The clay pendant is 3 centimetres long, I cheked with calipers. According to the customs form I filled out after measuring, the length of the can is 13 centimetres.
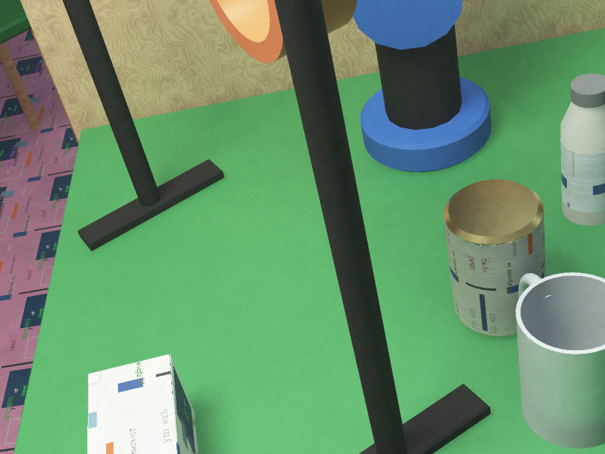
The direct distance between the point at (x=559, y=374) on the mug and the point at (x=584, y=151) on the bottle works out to 25 centimetres.
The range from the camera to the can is 75 centimetres.
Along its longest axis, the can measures 13 centimetres.
